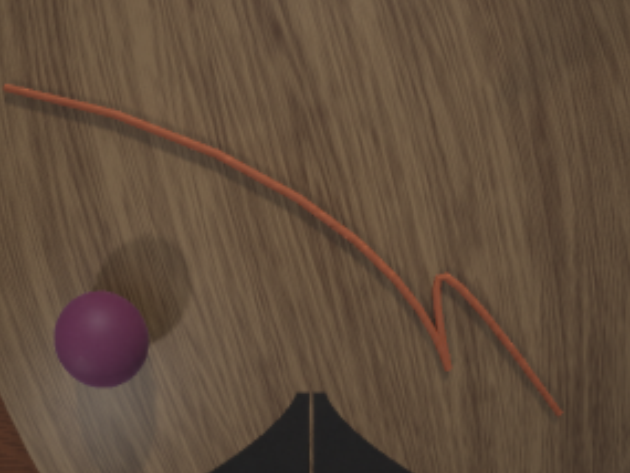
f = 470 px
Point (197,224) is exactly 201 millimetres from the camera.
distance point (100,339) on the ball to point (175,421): 74 millimetres
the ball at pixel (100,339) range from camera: 168 millimetres
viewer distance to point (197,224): 201 millimetres
